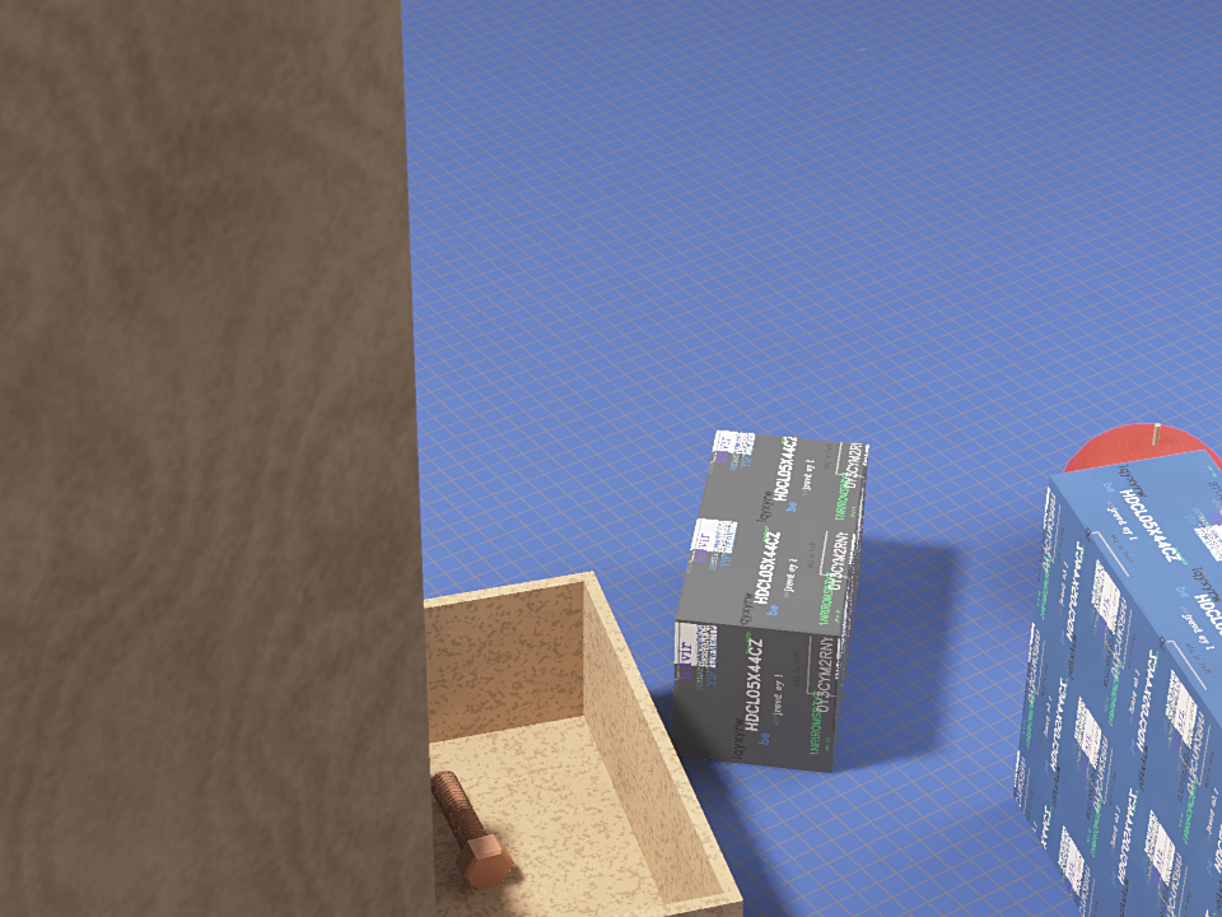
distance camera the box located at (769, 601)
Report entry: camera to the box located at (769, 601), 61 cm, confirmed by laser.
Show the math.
Distance from the camera = 61.0 cm (your figure)
Answer: 61.0 cm
